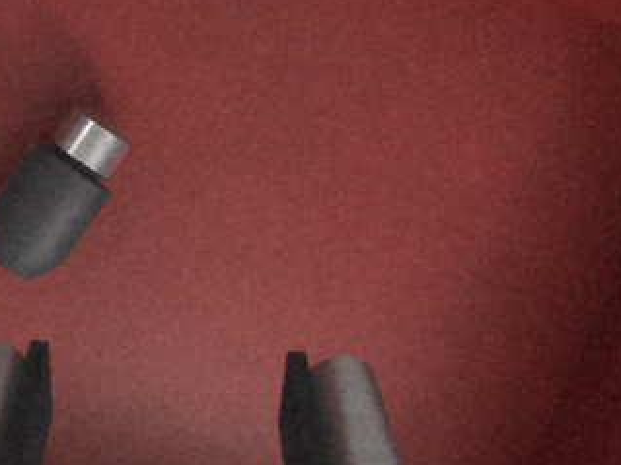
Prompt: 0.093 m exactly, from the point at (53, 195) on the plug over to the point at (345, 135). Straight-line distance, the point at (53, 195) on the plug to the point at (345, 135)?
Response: 0.093 m

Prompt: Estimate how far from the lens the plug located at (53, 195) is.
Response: 0.185 m

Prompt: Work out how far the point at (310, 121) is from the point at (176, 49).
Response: 0.046 m

